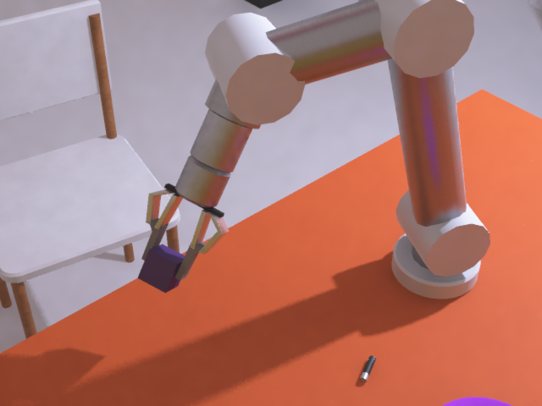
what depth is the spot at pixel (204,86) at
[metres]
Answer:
3.289 meters
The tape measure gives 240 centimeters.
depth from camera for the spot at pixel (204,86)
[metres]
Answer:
2.4 meters
